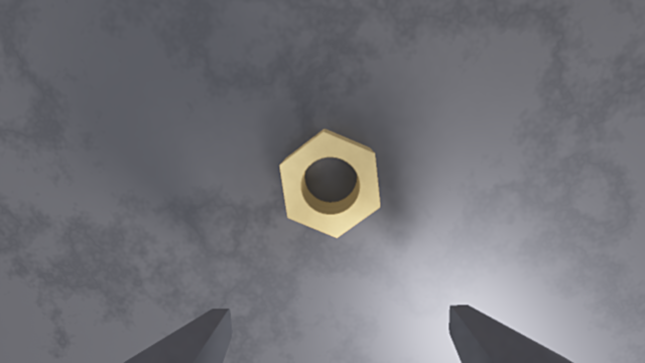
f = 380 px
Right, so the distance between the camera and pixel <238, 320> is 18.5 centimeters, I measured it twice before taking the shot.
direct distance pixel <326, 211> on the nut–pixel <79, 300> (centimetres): 13.1
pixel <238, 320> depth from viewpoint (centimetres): 18.5
